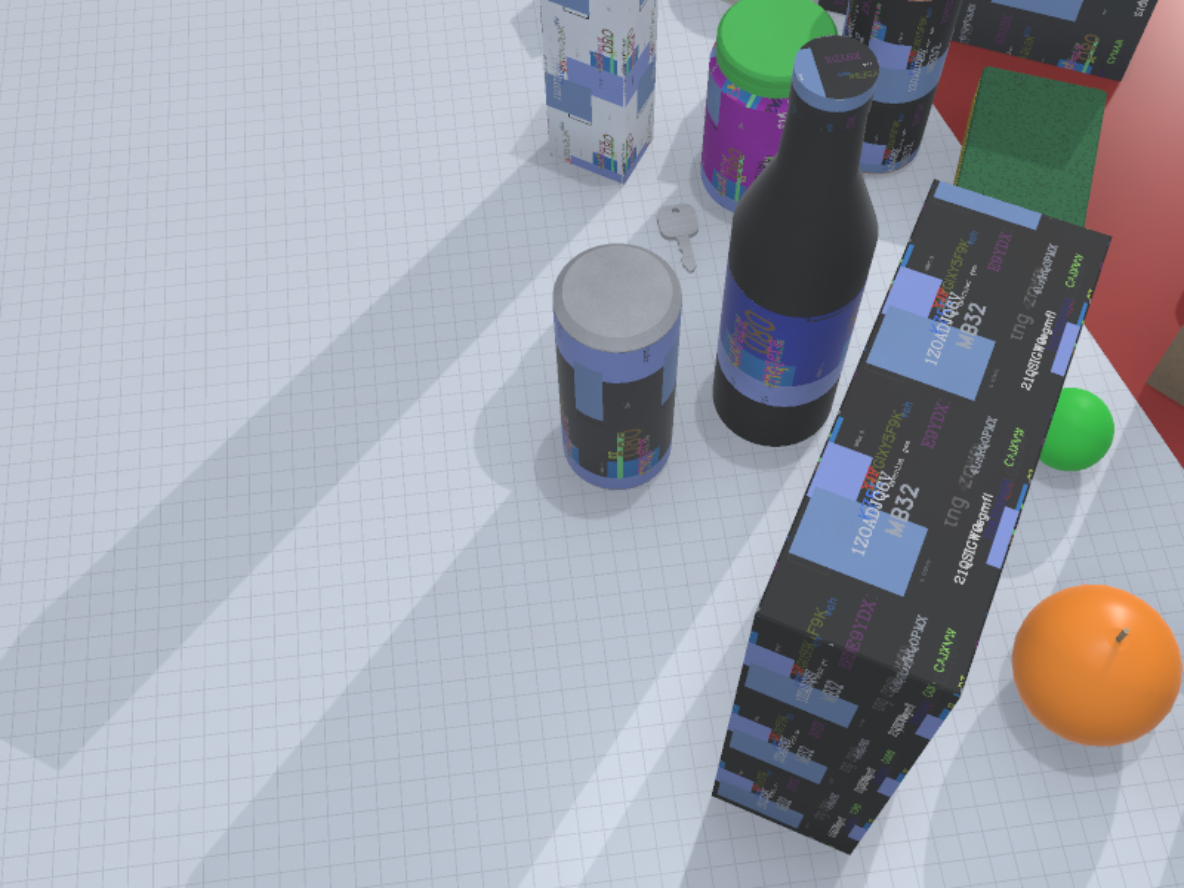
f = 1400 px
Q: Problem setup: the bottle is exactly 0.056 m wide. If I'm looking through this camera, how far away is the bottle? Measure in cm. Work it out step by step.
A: Real size = 5.6 cm (from the question)
Opposite edges: (731, 231), (873, 250)
Apparent size = √((873 - 731)² + (250 - 231)²) = 143 px
Depth = focal length × real size / apparent size = 1400 × 5.6 / 143 = 54.8 cm
